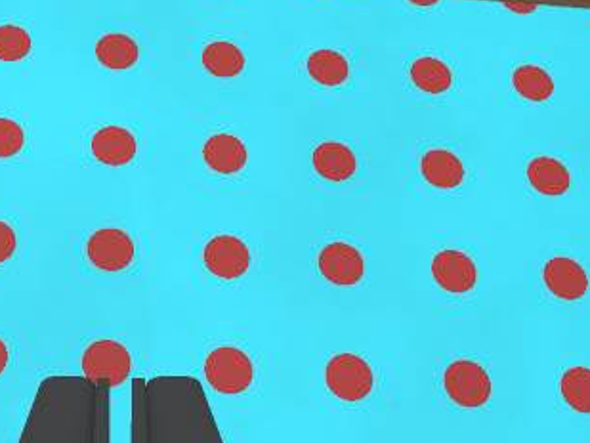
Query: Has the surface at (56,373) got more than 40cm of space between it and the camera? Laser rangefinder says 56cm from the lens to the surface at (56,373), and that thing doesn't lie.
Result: yes
